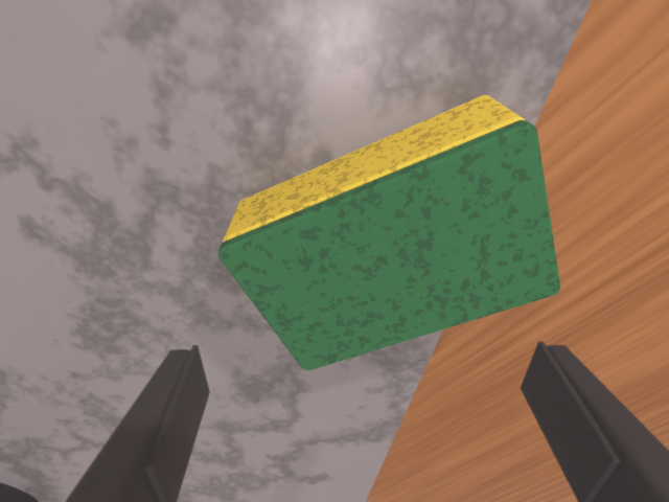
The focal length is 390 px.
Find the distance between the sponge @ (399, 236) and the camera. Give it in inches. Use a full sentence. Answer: The sponge @ (399, 236) has a depth from the camera of 4.9 inches.
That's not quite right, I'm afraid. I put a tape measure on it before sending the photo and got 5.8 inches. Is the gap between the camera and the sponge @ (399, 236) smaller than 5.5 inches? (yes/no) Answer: No
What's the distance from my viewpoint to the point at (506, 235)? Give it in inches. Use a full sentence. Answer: The camera is separated from the point at (506, 235) by 5.8 inches.
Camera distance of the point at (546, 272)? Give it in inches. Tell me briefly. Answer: The point at (546, 272) is at a depth of 6.2 inches.
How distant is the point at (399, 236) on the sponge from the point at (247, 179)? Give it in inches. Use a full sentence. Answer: The direct distance between the point at (399, 236) on the sponge and the point at (247, 179) works out to 3.1 inches.
